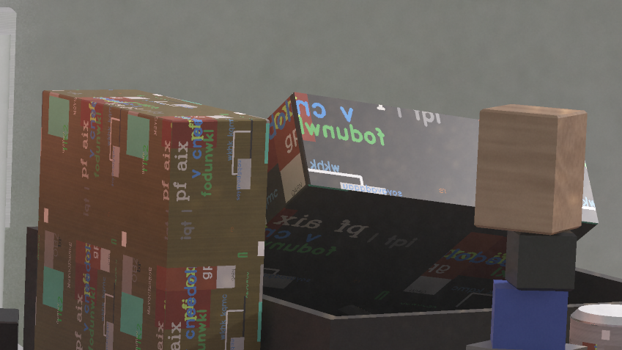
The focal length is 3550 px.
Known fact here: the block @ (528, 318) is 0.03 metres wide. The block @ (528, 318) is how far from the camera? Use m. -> 1.42
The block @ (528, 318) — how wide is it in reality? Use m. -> 0.03
